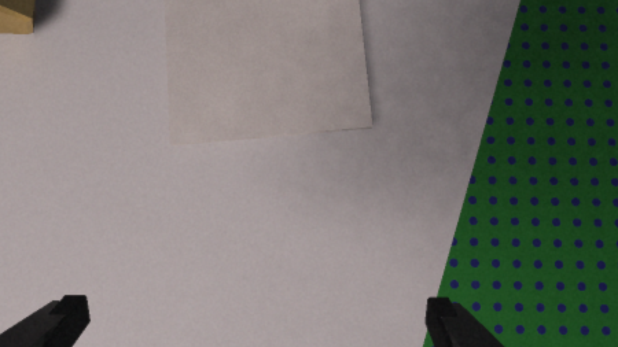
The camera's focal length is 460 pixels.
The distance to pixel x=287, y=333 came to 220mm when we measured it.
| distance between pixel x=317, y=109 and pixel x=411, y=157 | 53mm |
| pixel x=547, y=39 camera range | 240mm |
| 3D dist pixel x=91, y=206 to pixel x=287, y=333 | 115mm |
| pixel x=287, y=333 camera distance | 220mm |
